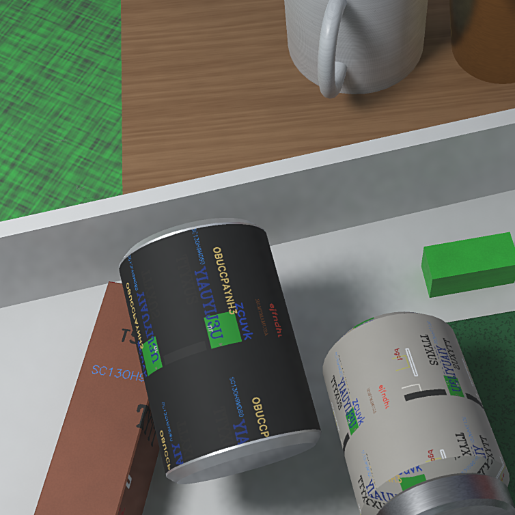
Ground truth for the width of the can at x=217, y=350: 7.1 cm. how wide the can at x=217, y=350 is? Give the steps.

True span = 7.1 cm (from the question)
No estimate is needed, so the answer is 7.1 cm.
